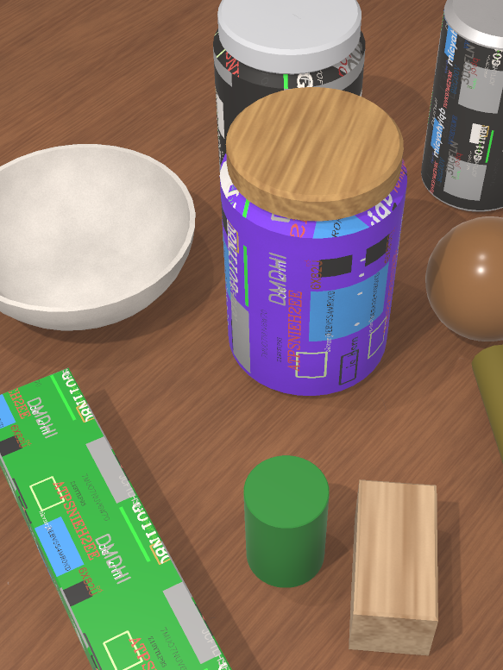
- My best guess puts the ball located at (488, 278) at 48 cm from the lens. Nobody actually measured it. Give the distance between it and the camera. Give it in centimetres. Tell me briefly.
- The ball located at (488, 278) sits about 51.9 cm away.
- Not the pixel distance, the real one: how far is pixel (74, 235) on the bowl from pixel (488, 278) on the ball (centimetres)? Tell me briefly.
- Close to 24.8 cm.
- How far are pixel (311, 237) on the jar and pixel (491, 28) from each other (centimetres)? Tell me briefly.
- Looks like 18.4 cm.
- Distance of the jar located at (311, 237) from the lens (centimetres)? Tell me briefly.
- Maybe 45.2 cm.
